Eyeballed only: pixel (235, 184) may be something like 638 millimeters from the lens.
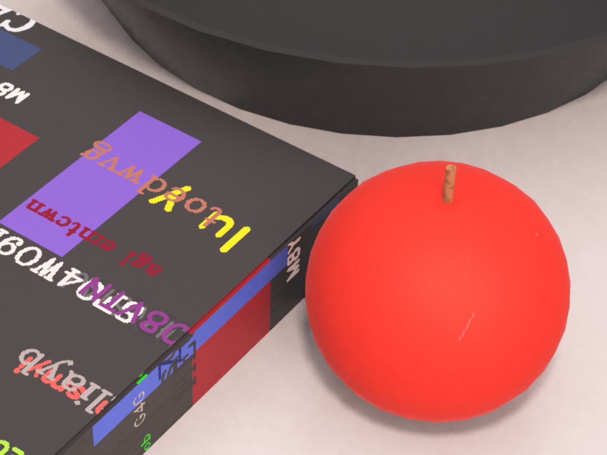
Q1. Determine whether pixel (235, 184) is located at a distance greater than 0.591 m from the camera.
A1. no

